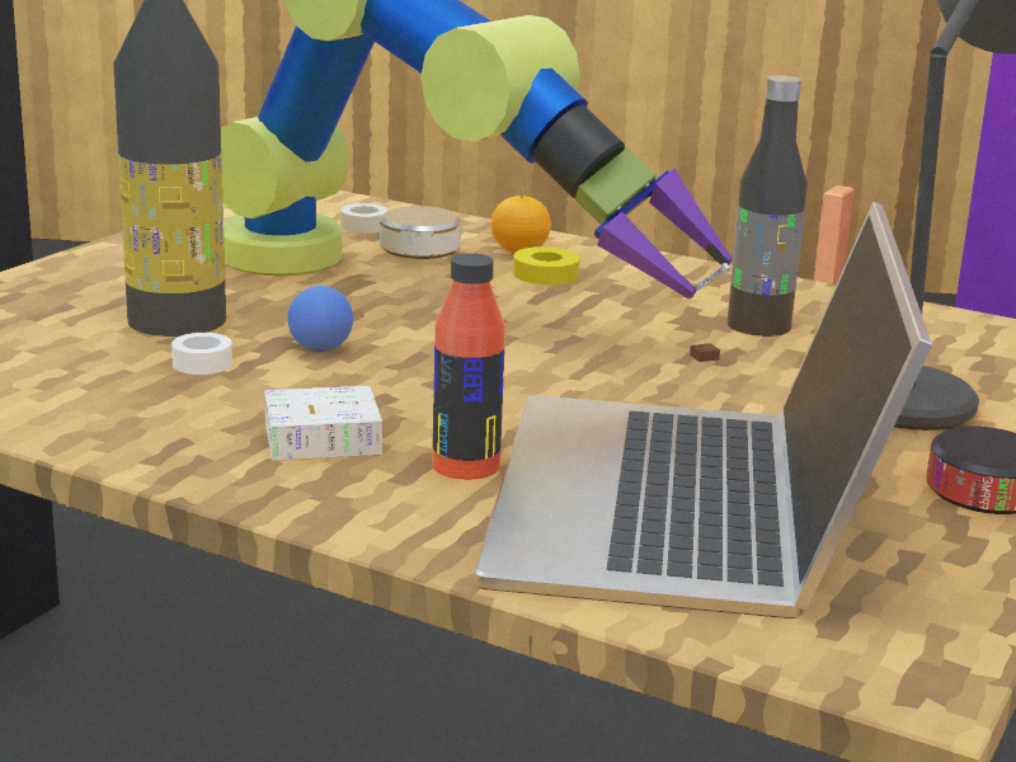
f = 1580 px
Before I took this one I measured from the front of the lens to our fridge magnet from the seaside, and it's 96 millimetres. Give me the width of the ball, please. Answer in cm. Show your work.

Distance from the camera ≈ 134.9 cm
Opposite edges: (297, 295), (342, 340)
Size in the image = √((342 - 297)² + (340 - 295)²) = 64 px
True size = distance from the camera · size in the image / focal length = 134.9 · 64 / 1580 = 5.5 cm
